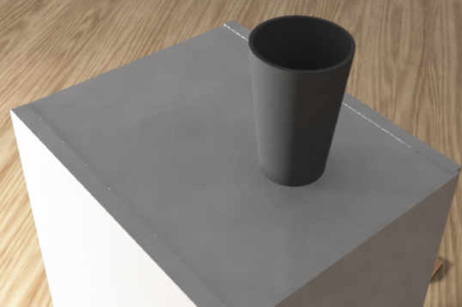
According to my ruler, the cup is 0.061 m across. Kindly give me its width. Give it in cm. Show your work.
True span = 6.1 cm (your figure)
Answer: 6.1 cm
